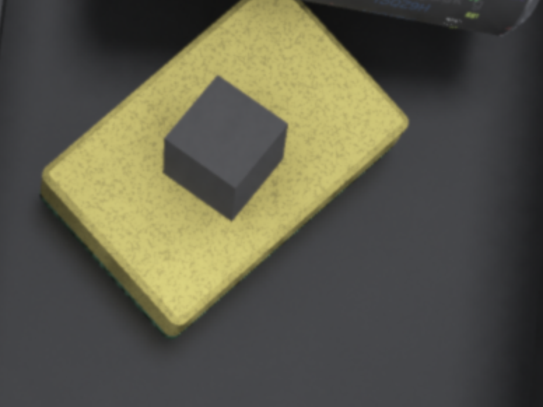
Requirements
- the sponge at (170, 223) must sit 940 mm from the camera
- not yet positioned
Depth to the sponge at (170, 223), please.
The sponge at (170, 223) has a depth from the camera of 778 mm.
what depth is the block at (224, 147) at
The block at (224, 147) has a depth from the camera of 754 mm.
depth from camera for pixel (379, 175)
The camera depth at pixel (379, 175) is 820 mm.
